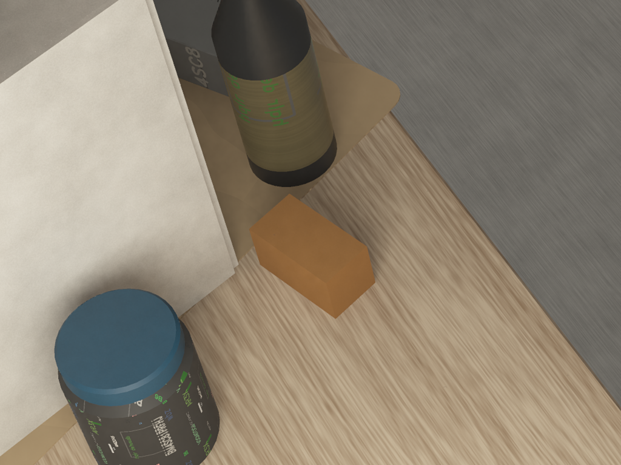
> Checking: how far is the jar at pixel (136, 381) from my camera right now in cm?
103 cm
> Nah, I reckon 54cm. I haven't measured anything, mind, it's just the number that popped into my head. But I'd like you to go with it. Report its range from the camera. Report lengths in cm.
103 cm
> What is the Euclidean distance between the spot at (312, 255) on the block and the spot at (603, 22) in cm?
104 cm
